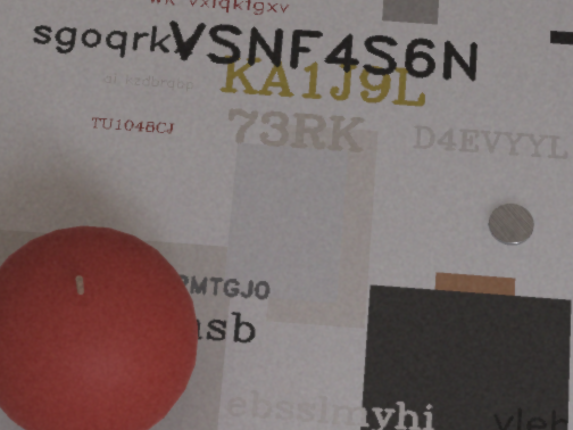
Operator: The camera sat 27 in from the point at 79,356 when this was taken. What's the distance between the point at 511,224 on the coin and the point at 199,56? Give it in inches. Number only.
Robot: 4.5
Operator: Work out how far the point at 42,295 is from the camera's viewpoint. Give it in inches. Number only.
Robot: 27.2
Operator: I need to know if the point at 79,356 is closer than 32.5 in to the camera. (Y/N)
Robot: Y.
